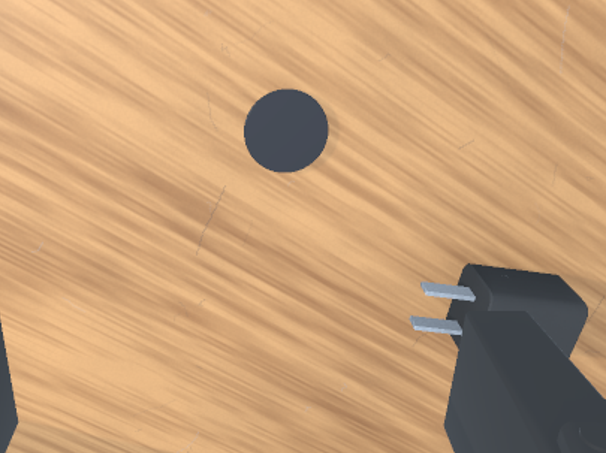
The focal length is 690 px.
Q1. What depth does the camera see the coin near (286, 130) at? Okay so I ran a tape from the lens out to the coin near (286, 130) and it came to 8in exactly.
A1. 8in

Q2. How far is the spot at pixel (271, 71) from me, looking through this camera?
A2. 7.8in

